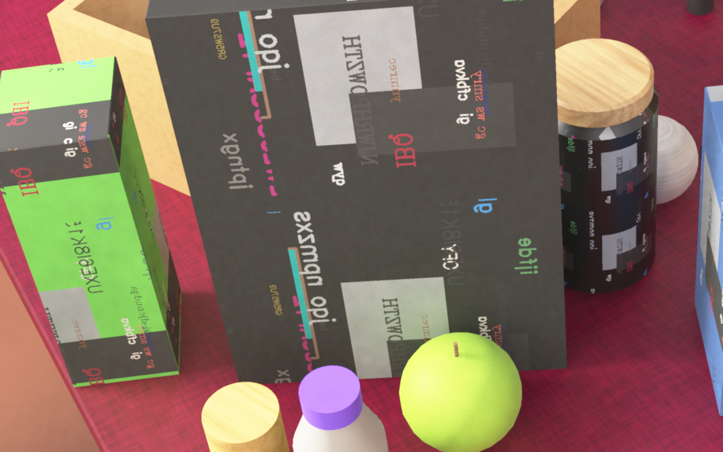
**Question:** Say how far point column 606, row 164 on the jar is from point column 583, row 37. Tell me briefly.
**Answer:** ~15.1 centimeters

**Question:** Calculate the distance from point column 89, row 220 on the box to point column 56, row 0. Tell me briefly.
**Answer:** It comes to 44.5 centimeters.

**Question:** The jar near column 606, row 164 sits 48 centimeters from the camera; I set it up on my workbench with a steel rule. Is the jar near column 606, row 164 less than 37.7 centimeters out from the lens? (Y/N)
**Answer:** N

